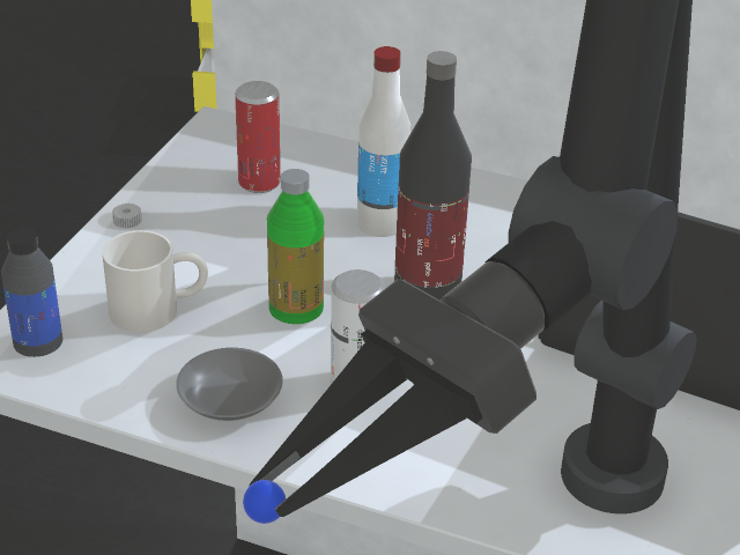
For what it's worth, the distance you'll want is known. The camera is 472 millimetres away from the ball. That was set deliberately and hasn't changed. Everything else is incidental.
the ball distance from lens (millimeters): 472
